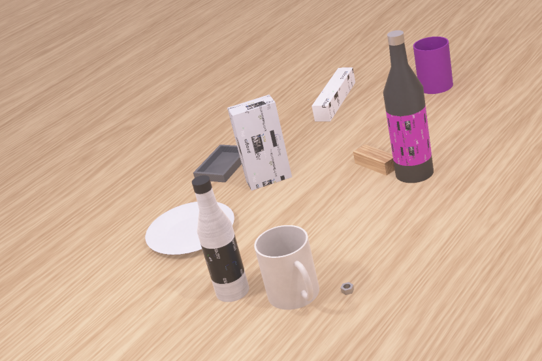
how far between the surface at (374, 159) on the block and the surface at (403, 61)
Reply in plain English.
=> Straight-line distance, the surface at (374, 159) on the block to the surface at (403, 61): 24 cm.
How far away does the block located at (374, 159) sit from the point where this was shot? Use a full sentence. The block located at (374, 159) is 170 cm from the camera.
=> The block located at (374, 159) has a depth from the camera of 170 cm.
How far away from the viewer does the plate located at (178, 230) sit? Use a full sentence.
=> The plate located at (178, 230) sits 167 cm from the camera.
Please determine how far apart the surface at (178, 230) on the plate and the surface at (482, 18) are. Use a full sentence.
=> In the real scene, the surface at (178, 230) on the plate and the surface at (482, 18) are separated by 113 cm, point to point.
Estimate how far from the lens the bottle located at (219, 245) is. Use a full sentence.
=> The distance from the camera to the bottle located at (219, 245) is 138 cm.
